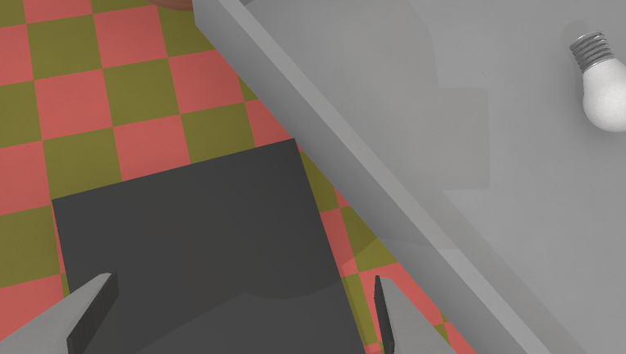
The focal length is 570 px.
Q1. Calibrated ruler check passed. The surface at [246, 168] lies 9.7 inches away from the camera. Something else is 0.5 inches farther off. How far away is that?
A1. 10.2 inches

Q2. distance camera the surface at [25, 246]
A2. about 9.2 inches

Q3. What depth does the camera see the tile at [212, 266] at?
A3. about 9.1 inches

